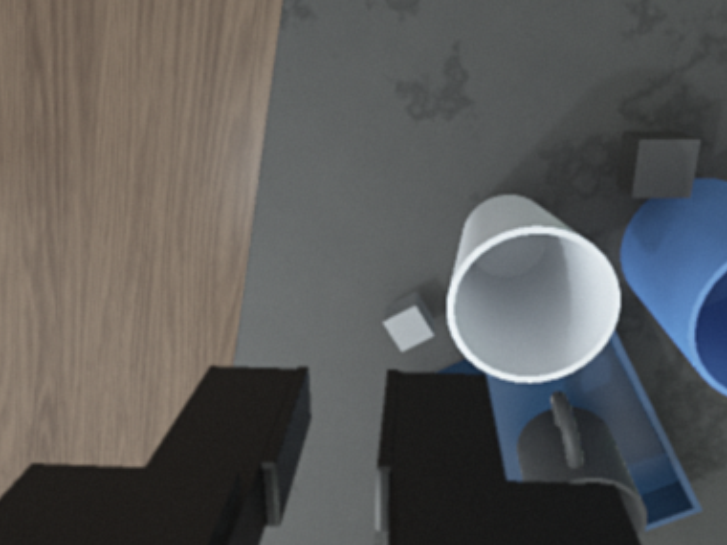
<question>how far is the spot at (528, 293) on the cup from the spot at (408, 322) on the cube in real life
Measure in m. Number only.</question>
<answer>0.081</answer>
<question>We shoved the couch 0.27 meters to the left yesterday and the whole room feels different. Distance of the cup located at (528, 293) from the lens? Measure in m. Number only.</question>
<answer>0.375</answer>
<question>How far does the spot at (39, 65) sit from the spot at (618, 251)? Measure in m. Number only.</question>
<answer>1.231</answer>
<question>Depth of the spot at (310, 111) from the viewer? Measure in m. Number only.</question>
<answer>0.382</answer>
